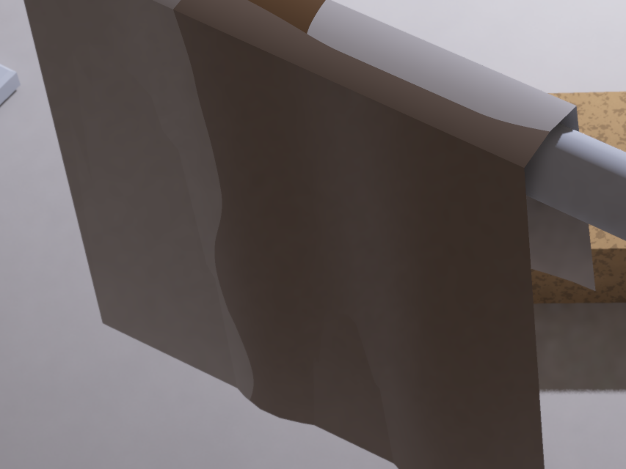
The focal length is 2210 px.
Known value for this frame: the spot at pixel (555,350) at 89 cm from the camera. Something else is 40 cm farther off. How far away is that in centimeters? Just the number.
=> 129
